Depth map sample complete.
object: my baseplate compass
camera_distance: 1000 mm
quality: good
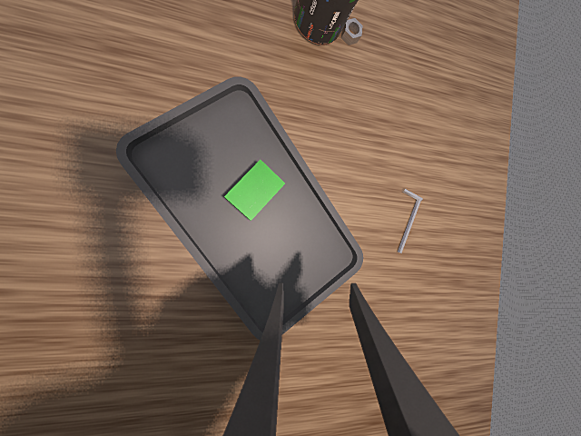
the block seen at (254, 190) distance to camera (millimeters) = 196
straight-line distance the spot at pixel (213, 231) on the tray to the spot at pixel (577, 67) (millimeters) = 2944
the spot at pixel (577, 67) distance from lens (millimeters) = 1682
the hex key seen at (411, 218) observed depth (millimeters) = 258
